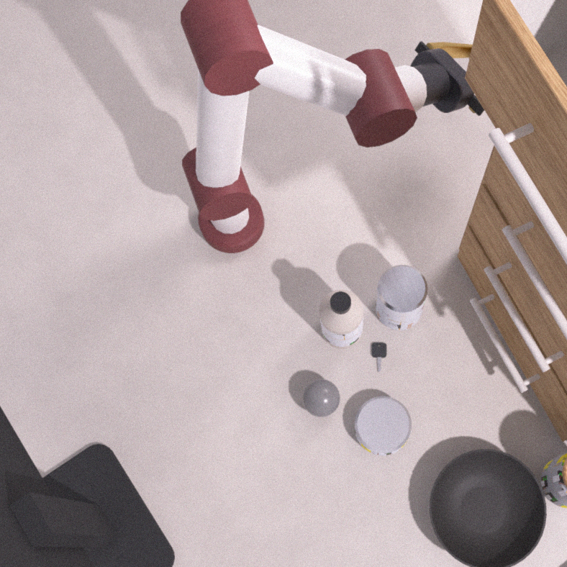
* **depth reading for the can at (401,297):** 1.203 m
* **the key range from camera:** 1.285 m
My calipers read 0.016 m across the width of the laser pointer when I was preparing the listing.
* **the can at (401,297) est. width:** 0.071 m
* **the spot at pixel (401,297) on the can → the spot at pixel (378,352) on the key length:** 0.125 m
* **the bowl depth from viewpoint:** 1.215 m
